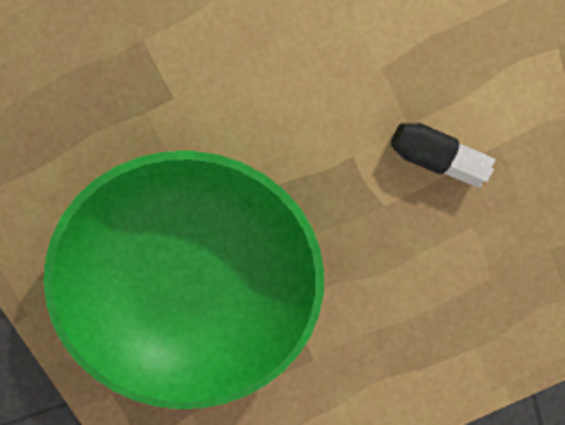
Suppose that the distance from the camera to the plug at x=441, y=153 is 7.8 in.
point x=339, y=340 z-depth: 8.9 in
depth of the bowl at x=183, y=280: 8.2 in
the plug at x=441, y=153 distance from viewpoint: 7.8 in
